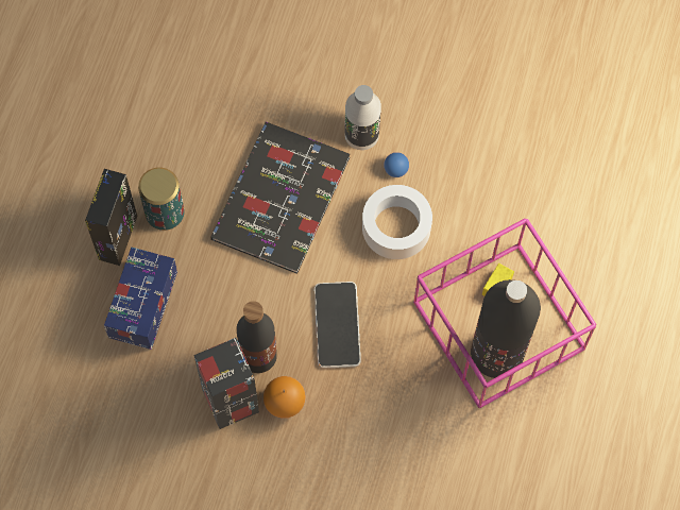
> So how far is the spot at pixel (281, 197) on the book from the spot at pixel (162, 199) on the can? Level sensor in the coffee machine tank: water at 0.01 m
0.22 m
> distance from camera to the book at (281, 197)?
2.93 m
